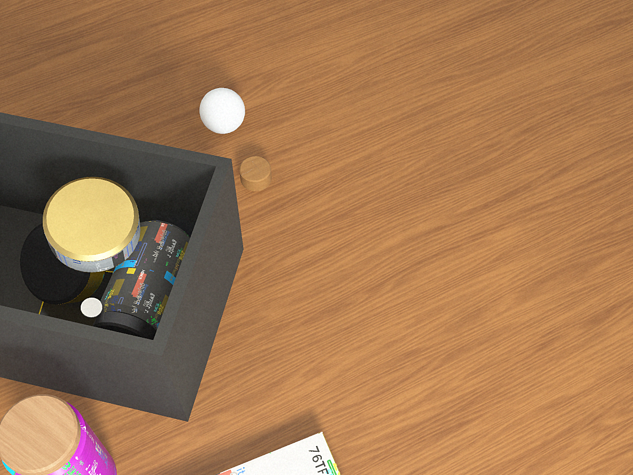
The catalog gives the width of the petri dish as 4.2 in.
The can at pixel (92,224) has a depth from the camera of 29.7 in.
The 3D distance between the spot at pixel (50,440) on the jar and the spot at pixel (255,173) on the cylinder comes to 15.5 in.
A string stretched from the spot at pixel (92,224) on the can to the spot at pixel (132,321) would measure 3.8 in.
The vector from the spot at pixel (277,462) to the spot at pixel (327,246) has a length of 9.8 in.
